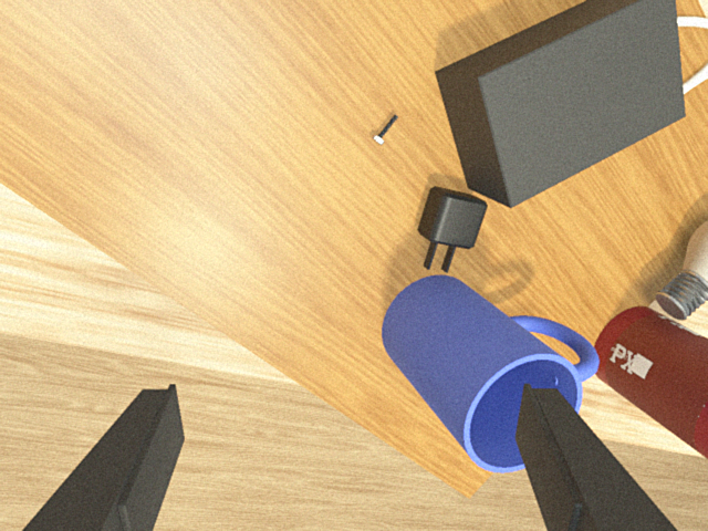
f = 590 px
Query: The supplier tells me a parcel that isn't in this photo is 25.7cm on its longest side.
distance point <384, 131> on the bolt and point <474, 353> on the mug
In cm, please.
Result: 12.6 centimetres
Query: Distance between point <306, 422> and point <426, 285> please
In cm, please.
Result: 100.2 centimetres
